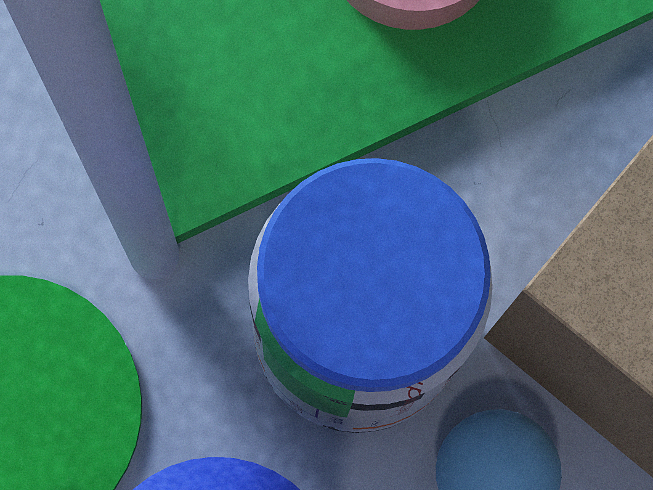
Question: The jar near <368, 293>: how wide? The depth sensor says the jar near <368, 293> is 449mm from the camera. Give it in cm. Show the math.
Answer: Distance from the camera = 44.9 cm (your figure)
Opposite edges: (270, 215), (457, 370)
Size in pixels = sqrt((457 - 270)^2 + (370 - 215)^2) = 243 px
Focal length: about 1510 px
Real size = distance from the camera * size in pixels / focal length = 44.9 * 243 / 1510 = 7.2 cm
